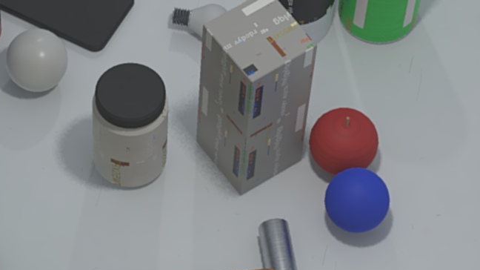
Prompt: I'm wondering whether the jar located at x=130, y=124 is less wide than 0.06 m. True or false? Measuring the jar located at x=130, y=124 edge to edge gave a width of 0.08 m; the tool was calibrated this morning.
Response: false

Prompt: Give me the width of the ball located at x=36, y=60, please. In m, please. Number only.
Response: 0.07

